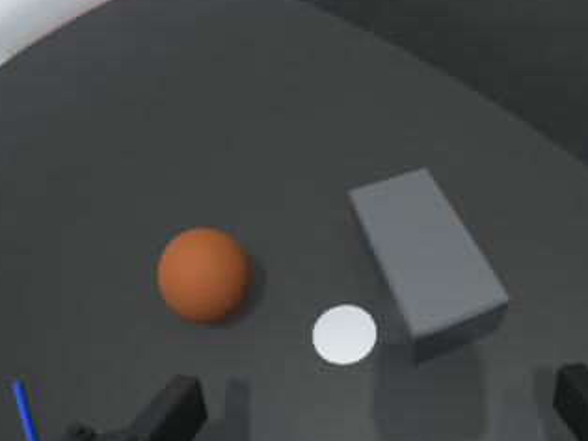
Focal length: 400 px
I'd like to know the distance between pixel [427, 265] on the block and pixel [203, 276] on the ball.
Around 8.1 centimeters.
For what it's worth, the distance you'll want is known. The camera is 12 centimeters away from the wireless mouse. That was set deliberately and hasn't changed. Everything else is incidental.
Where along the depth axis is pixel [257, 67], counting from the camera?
Close to 32.2 centimeters.
